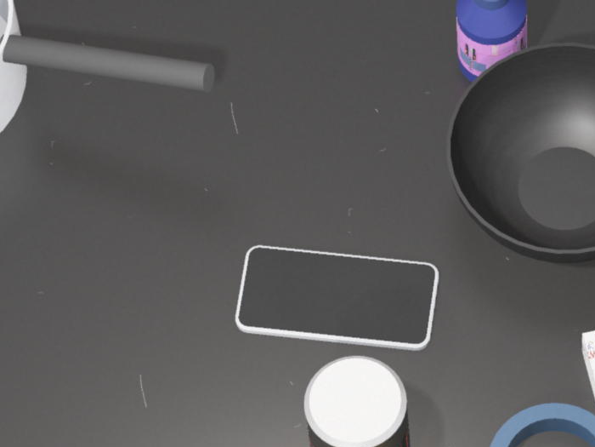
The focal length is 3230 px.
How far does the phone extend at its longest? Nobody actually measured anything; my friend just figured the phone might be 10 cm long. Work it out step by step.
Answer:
Depth ≈ 247.6 cm
Edge pixels: (240, 287), (434, 308)
Apparent span = √((434 − 240)² + (308 − 287)²) = 195 px
Physical span = depth × apparent span / focal length = 247.6 × 195 / 3230 = 14.9 cm
